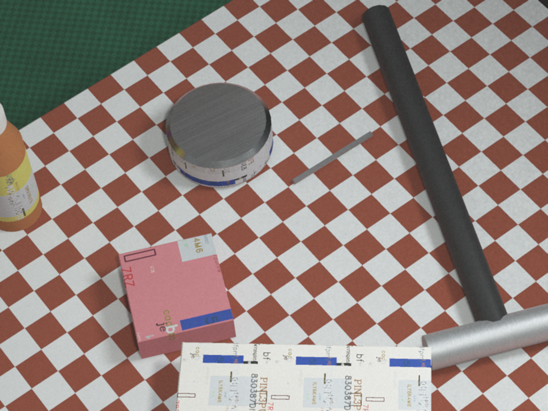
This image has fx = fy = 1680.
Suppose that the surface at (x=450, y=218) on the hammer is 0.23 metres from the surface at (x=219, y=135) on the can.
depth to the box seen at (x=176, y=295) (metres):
1.49
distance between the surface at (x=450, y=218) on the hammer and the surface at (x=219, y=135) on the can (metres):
0.23
